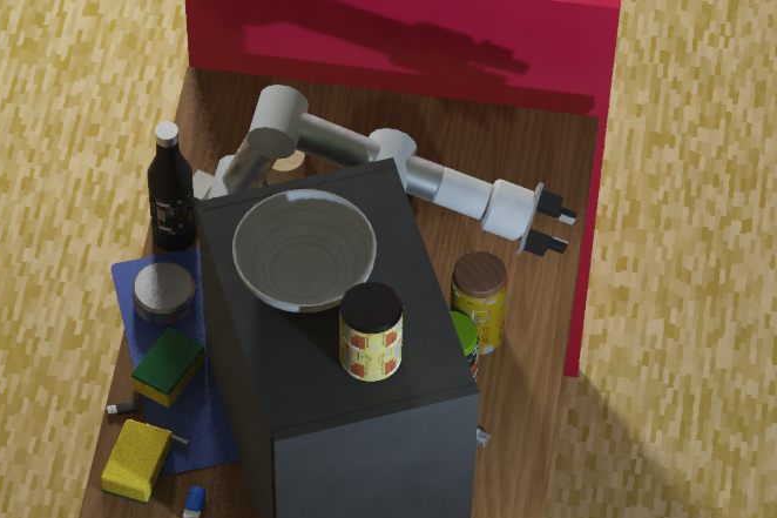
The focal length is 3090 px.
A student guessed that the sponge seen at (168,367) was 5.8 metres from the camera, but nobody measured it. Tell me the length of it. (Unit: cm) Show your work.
Depth: about 404.6 cm
Edges: (146, 395), (190, 339)
Span in the image = sqrt((190 - 146)^2 + (395 - 339)^2) = 71 px
True span = depth * span in the image / focal length = 404.6 * 71 / 3090 = 9.3 cm
